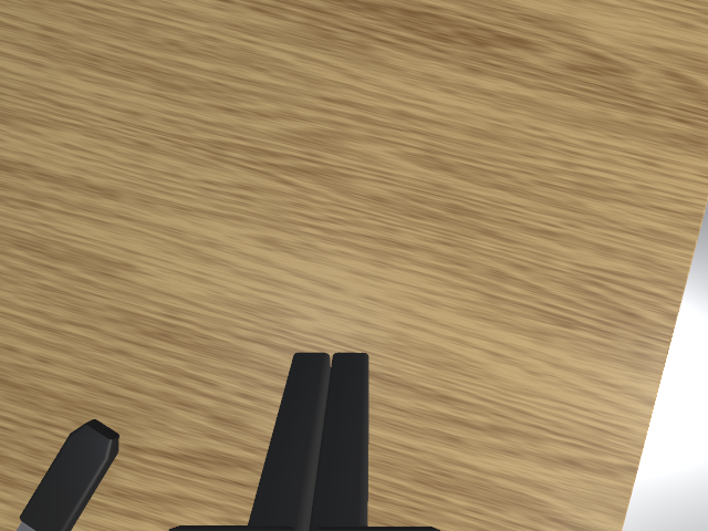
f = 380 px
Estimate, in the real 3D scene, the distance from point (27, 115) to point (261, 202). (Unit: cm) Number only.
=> 9.9
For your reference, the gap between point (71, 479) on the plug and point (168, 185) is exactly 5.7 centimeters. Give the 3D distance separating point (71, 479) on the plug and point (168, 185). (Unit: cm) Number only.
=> 5.7
